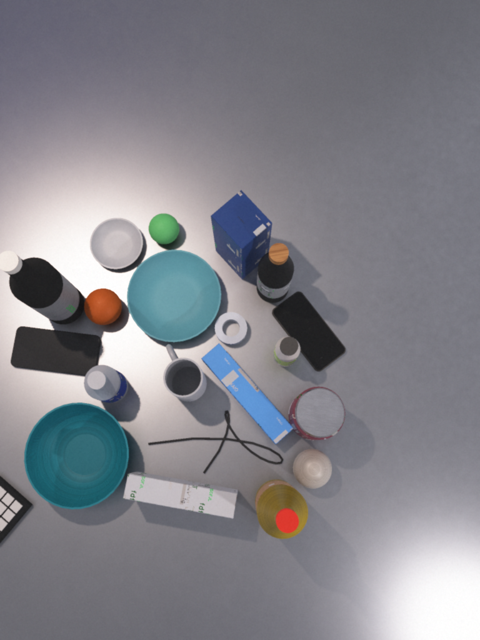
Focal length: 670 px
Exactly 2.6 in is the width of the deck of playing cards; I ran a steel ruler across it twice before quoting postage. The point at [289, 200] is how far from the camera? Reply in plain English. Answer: The camera is 50.1 in from the point at [289, 200].
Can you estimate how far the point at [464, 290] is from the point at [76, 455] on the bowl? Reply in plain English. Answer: Looks like 30.2 in.
